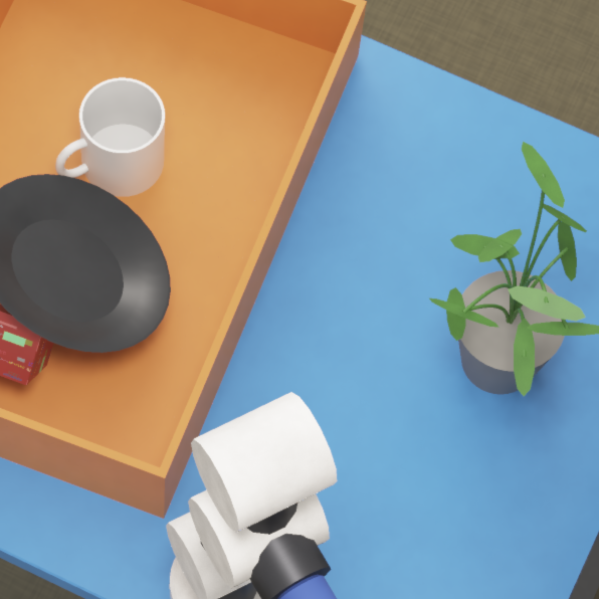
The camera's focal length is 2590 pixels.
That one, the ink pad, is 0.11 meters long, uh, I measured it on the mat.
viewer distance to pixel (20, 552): 2.68 meters.
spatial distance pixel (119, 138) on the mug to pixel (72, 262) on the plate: 0.19 meters.
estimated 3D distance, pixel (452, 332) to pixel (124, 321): 0.36 meters.
